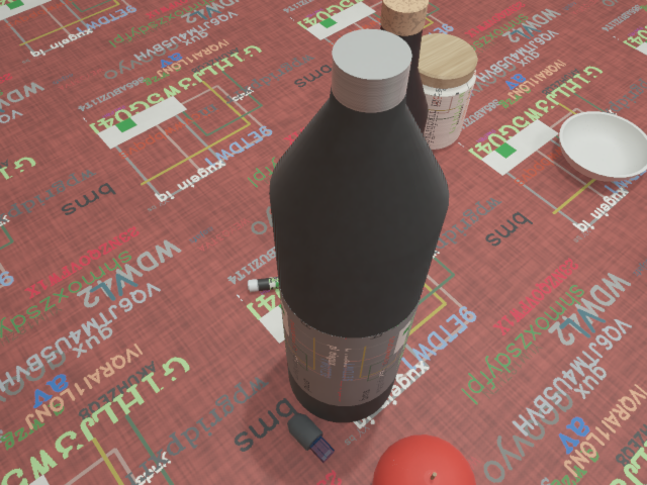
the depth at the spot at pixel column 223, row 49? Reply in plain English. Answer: The camera is 0.707 meters from the spot at pixel column 223, row 49.
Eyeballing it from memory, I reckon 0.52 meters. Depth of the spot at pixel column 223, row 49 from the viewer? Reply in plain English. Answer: Approximately 0.707 meters.
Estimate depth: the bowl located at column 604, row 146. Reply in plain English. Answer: 0.614 meters or so.
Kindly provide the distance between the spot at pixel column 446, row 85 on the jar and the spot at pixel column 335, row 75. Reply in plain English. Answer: It's about 0.352 meters.
